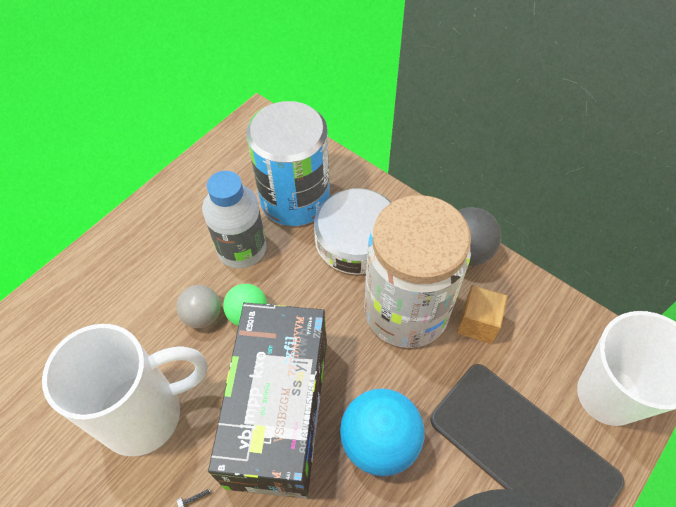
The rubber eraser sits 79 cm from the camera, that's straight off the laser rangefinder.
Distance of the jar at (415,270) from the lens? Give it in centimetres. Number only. 43.5
